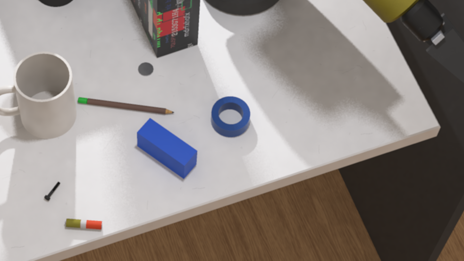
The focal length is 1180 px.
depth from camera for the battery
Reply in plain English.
The battery sits about 1.44 m away.

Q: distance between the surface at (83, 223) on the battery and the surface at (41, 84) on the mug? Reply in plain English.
It comes to 0.2 m.

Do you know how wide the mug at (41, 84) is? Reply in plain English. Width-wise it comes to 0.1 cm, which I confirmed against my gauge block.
That 0.1 cm doesn't fit this picture. I'd estimate 0.1 m.

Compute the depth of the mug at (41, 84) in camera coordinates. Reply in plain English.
1.52 m from the camera.

